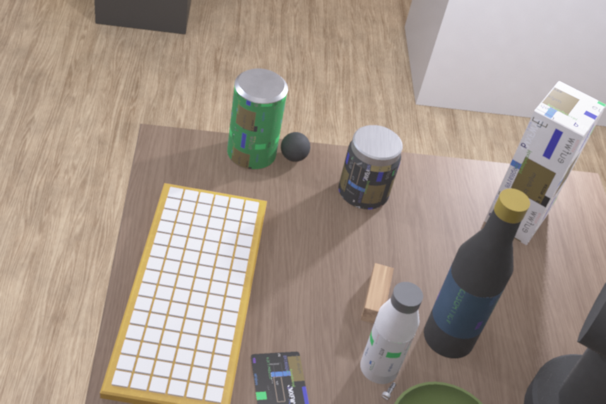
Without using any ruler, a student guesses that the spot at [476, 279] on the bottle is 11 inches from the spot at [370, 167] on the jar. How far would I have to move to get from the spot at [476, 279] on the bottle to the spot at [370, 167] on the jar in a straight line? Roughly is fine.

9 inches

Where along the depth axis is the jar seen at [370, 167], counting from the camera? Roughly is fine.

41 inches

